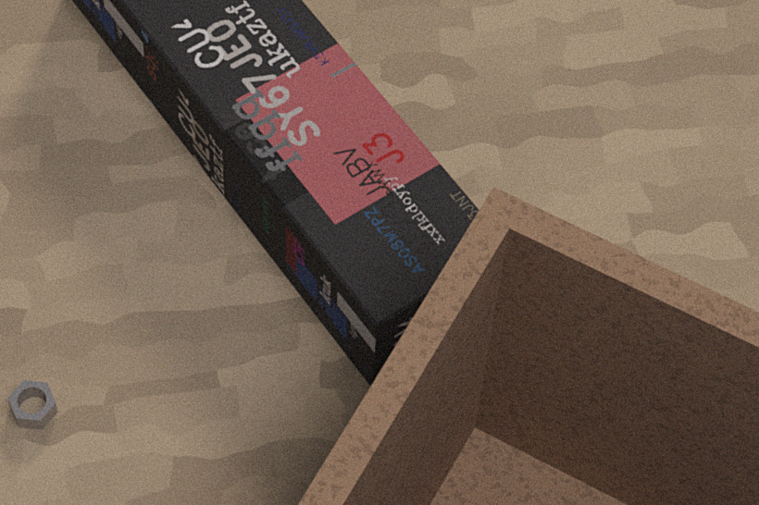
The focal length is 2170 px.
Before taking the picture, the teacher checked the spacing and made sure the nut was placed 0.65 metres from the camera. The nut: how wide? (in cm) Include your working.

Depth = 65.0 cm, as given
Endpoints: (12, 413), (53, 396)
Span in pixels = sqrt((53 - 12)**2 + (413 - 396)**2) = 44 px
Actual span = depth * span in pixels / focal length = 65.0 * 44 / 2170 = 1.3 cm
